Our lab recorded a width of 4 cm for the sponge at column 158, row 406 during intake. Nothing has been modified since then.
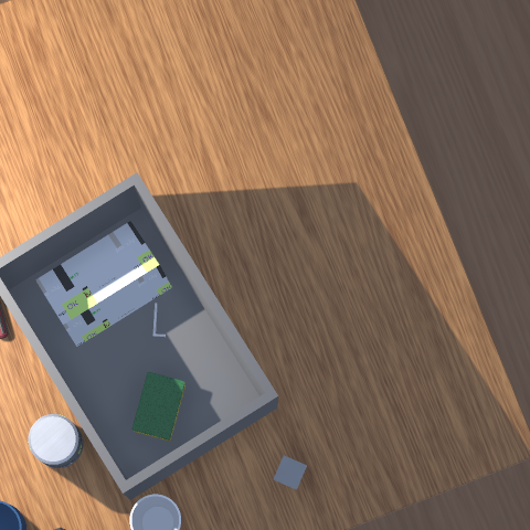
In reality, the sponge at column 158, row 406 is 4 cm wide.
